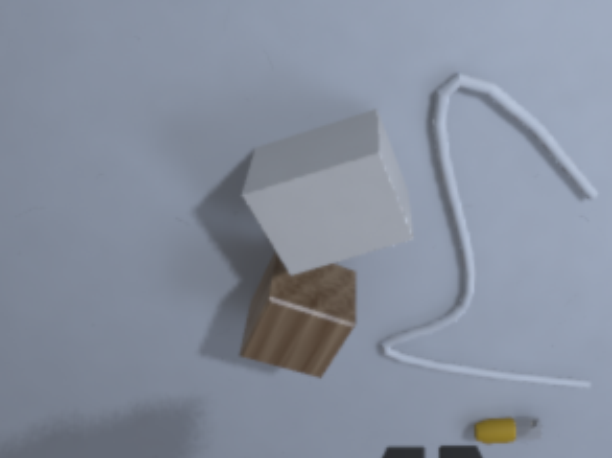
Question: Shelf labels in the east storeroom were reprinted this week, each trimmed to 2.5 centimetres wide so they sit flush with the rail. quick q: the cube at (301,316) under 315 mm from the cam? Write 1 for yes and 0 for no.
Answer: 1

